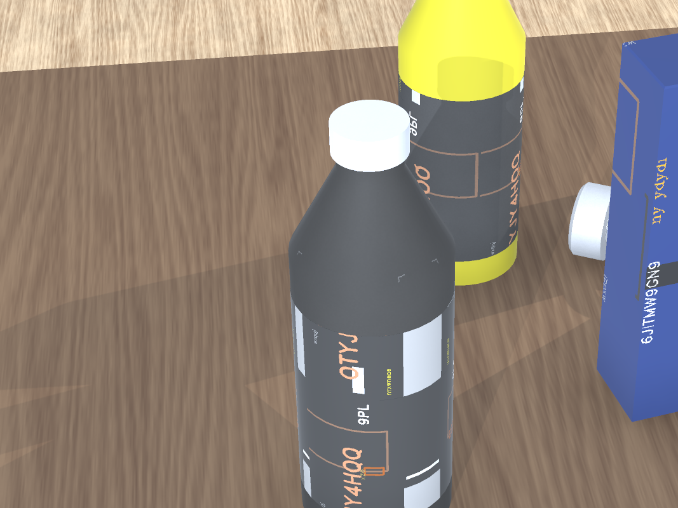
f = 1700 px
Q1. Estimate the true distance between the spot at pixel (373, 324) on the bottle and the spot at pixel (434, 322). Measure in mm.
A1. 27 millimetres

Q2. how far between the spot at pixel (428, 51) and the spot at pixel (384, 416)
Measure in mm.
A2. 200 millimetres

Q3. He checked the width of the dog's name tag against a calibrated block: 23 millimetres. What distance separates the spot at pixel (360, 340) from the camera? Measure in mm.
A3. 650 millimetres

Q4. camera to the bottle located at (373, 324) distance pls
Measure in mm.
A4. 645 millimetres

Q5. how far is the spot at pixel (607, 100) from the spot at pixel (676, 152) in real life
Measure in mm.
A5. 320 millimetres

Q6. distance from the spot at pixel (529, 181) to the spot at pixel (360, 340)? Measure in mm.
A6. 312 millimetres

